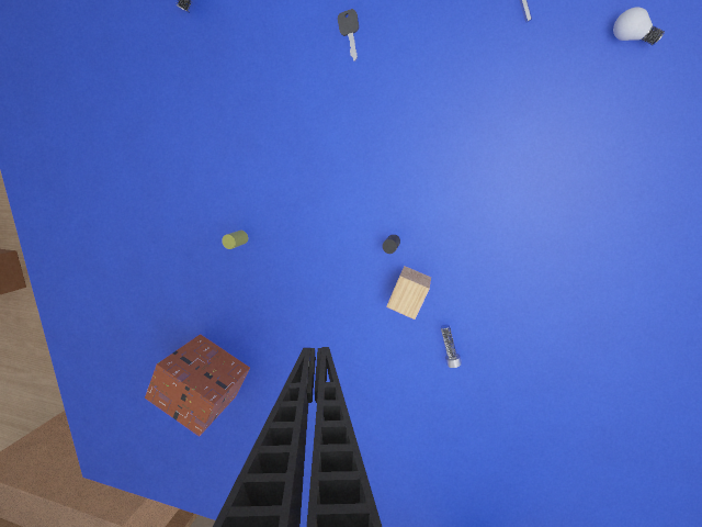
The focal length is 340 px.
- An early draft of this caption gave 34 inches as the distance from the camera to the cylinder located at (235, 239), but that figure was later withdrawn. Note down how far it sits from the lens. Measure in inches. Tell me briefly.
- Around 17.5 inches.
